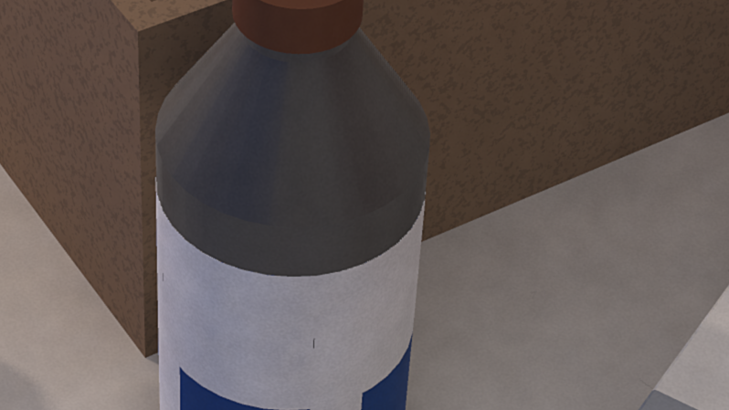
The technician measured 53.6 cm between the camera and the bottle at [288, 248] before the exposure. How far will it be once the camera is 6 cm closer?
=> 47.6 cm
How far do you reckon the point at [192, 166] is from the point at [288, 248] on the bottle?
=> 2.9 cm
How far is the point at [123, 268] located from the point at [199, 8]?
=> 9.6 cm
